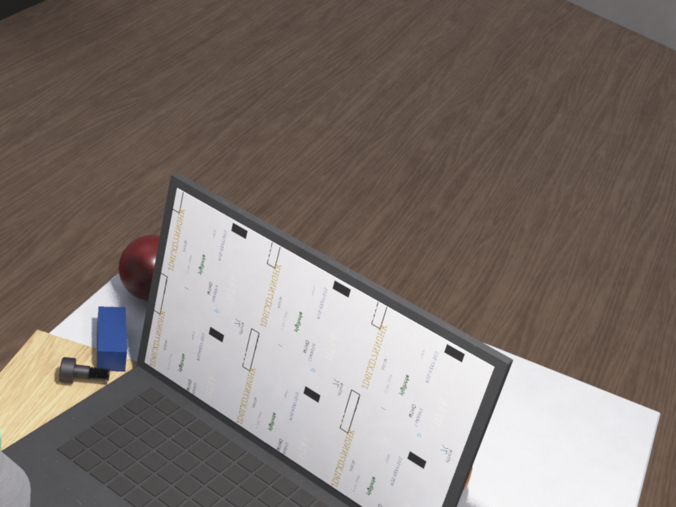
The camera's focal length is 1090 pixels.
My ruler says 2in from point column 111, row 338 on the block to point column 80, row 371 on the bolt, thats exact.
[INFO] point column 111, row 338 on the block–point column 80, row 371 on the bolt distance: 2in
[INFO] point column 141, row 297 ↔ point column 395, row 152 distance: 76in
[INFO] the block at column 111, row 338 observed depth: 43in
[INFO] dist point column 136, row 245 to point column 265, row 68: 88in
